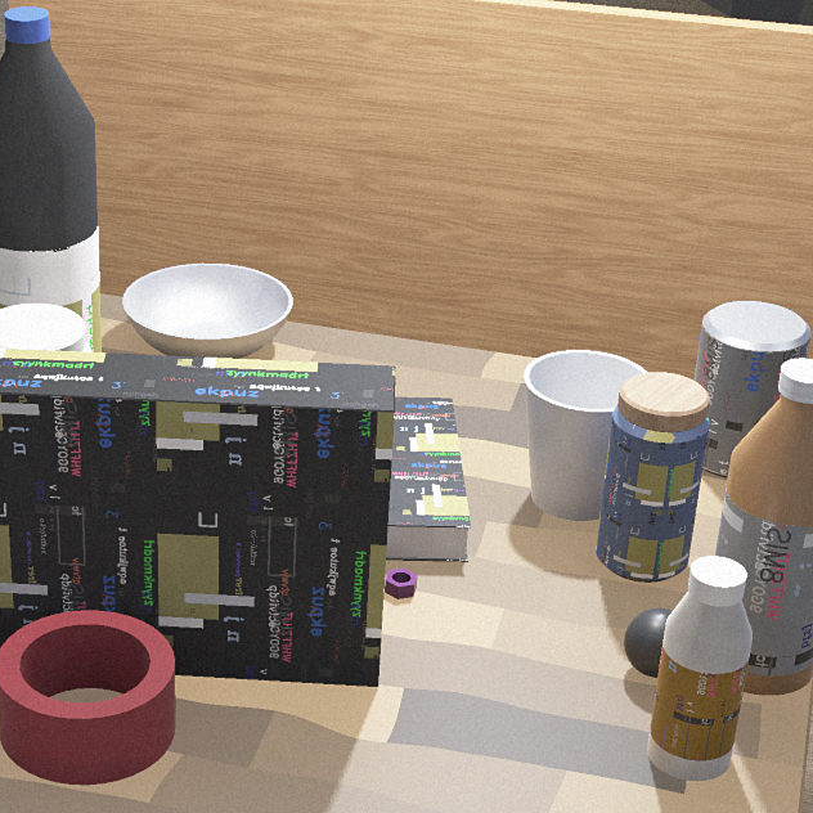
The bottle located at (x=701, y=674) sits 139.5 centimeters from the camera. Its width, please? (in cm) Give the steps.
Distance ≈ 139.5 cm (from the question)
Opposite edges: (661, 661), (746, 675)
Apparent span = √((746 - 661)² + (675 - 661)²) = 86 px
Focal length ≈ 1970 px
Actual span = distance × apparent span / focal length = 139.5 × 86 / 1970 = 6.1 cm
